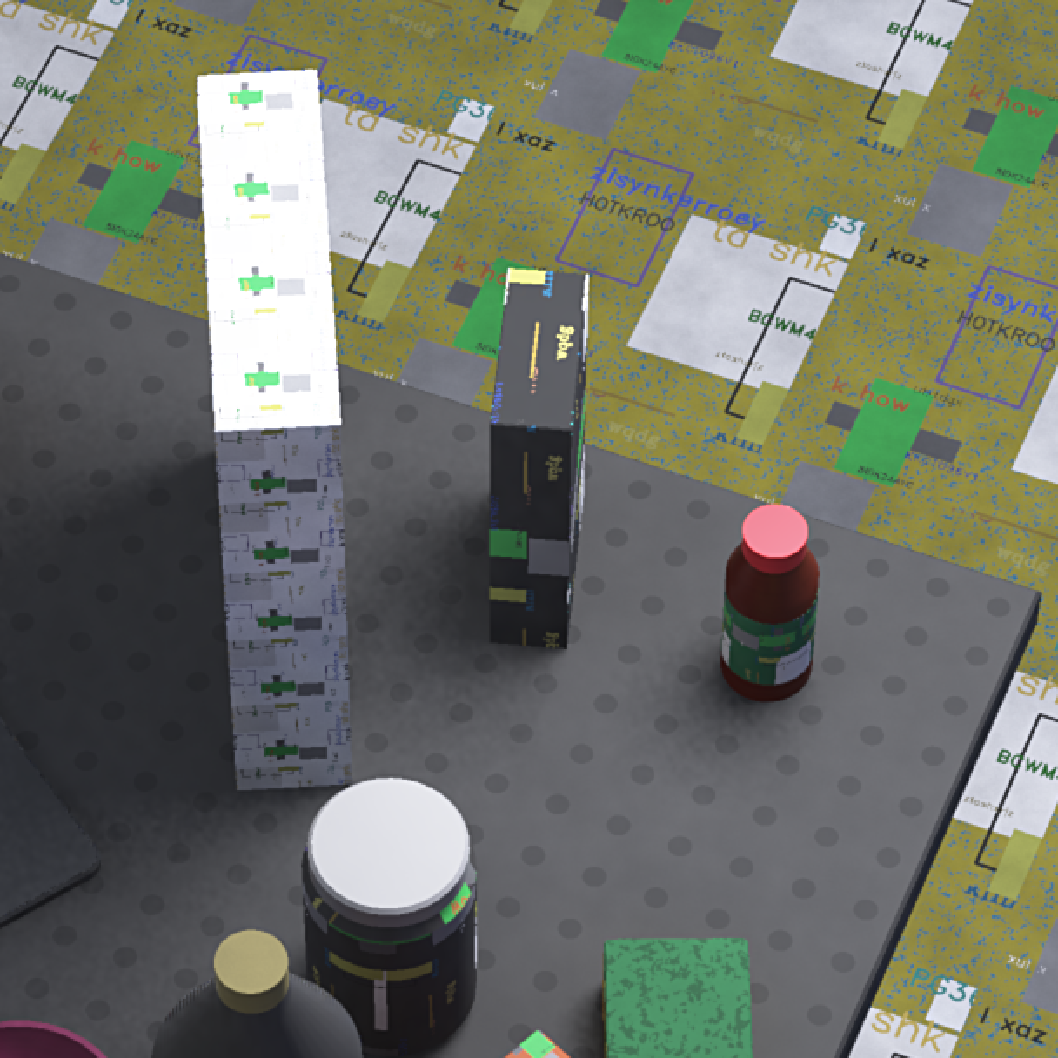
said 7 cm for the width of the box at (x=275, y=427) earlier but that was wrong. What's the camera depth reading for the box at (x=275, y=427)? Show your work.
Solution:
Actual size ~ 5.5 cm
Edge pixels: (214, 433), (339, 426)
Size in the image = sqrt((339 - 214)**2 + (433 - 426)**2) = 125 px
Focal length ~ 5990 px
Distance from the camera = focal length * actual size / size in the image = 5990 * 5.5 / 125 = 263.6 cm
